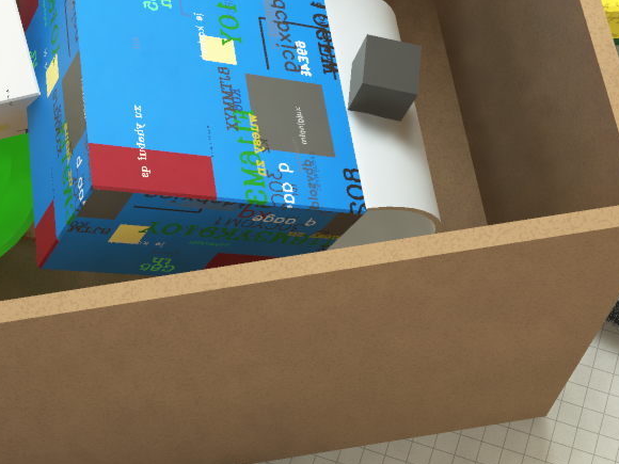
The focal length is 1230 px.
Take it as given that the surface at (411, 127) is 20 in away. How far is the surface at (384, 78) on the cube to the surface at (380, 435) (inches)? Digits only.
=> 5.7
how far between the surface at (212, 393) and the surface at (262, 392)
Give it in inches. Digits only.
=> 0.7
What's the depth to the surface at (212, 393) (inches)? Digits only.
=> 16.1
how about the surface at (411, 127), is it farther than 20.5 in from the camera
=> Nope.
